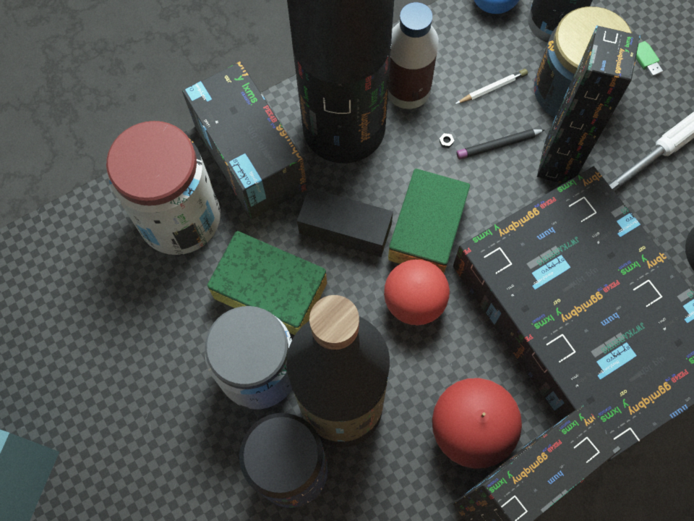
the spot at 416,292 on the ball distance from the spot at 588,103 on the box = 22.3 cm
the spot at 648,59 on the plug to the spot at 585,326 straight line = 33.3 cm
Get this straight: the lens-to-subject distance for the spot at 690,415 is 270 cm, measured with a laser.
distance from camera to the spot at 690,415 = 270 cm
